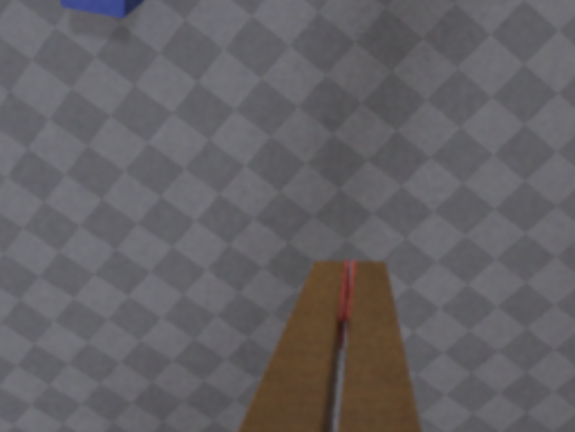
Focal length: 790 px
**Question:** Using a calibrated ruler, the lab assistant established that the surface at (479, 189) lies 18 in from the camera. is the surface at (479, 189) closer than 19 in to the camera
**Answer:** Yes.

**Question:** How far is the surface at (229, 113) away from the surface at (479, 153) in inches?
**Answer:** 5.7

